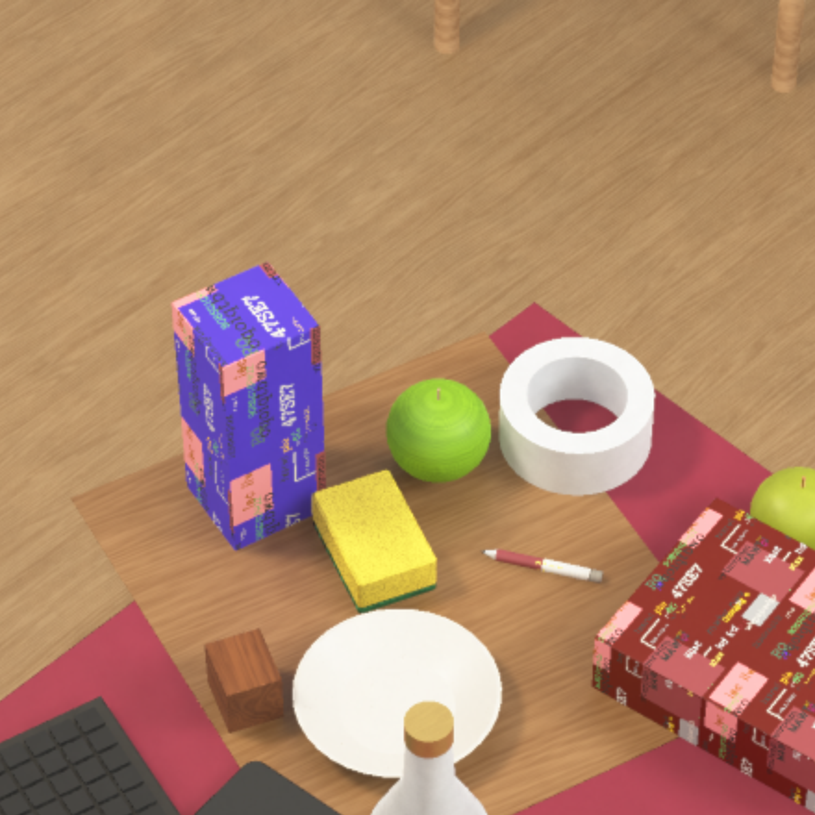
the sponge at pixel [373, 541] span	0.1 m
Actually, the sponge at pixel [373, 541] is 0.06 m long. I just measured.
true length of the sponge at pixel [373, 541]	0.06 m
